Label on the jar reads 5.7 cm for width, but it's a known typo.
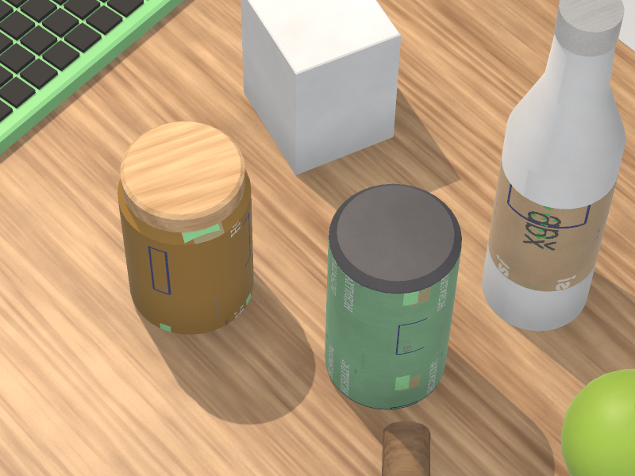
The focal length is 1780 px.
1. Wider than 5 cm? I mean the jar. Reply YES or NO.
YES
